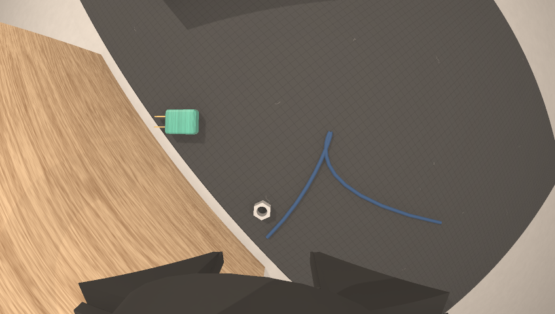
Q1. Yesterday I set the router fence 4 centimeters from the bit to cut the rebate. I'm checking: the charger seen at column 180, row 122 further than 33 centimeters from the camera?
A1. No

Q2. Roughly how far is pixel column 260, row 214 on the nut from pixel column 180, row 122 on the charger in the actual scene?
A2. 14 centimeters

